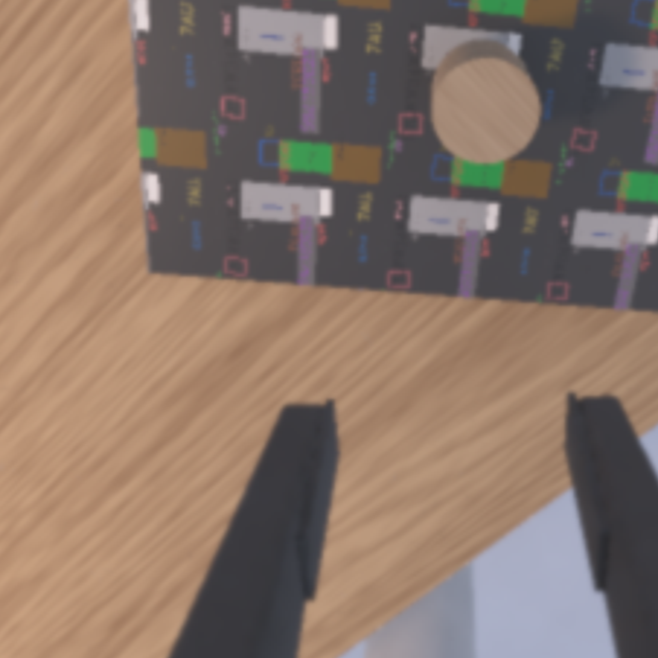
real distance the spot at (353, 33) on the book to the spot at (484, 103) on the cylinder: 47 millimeters.
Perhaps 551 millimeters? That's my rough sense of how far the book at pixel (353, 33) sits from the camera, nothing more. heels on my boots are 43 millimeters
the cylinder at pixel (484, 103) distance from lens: 196 millimeters.
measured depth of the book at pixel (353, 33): 217 millimeters.
